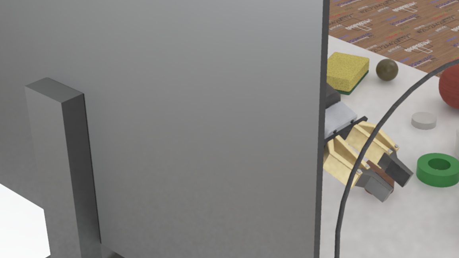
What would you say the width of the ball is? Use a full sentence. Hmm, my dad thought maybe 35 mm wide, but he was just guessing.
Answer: The ball has a width of 39 mm.
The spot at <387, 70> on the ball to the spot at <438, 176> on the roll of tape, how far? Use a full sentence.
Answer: The spot at <387, 70> on the ball and the spot at <438, 176> on the roll of tape are 327 mm apart.
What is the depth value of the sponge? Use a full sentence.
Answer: The sponge sits 1384 mm from the camera.
